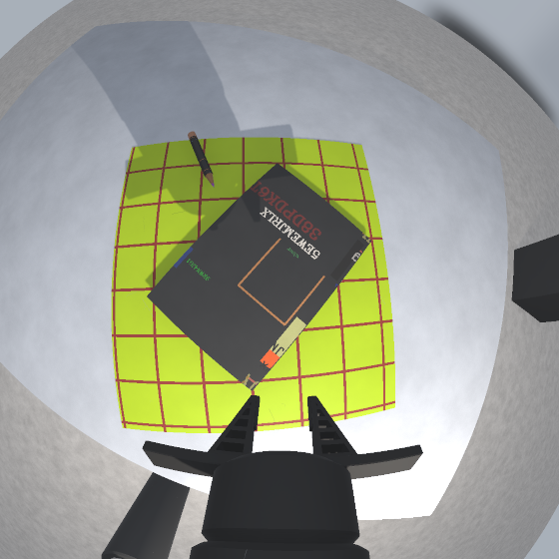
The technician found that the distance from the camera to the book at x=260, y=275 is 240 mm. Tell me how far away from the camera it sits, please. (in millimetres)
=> 240 mm.
